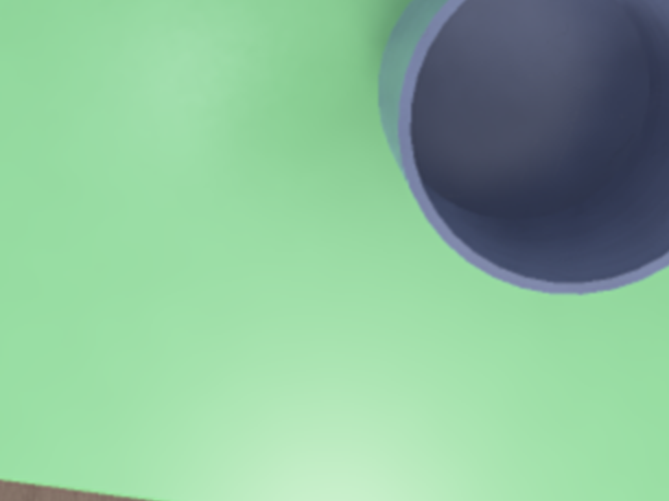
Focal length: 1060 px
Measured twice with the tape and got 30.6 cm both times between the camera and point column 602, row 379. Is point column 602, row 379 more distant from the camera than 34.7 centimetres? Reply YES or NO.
NO

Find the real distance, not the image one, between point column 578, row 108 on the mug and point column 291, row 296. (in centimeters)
9.3 centimetres

